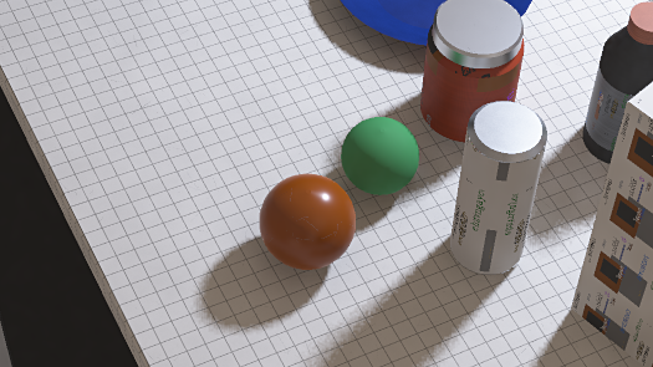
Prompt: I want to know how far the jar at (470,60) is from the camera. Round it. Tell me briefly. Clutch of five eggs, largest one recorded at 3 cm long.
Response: The jar at (470,60) has a depth from the camera of 109 cm.

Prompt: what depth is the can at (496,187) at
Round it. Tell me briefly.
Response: The z-distance from the camera to the can at (496,187) is 101 cm.

